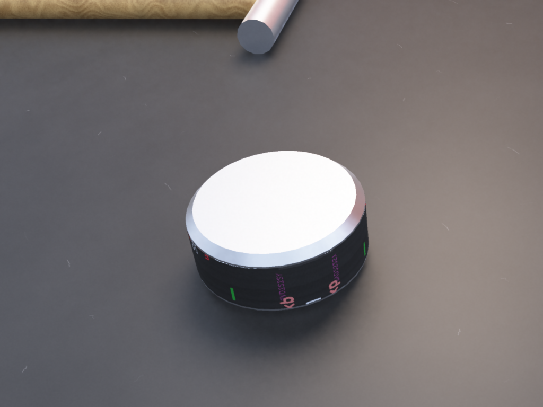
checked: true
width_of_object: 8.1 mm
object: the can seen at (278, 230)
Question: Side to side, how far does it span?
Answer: That 8.1 mm doesn't fit this picture. I'd estimate 8.1 cm.

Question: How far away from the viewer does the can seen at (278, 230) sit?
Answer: 35.8 cm

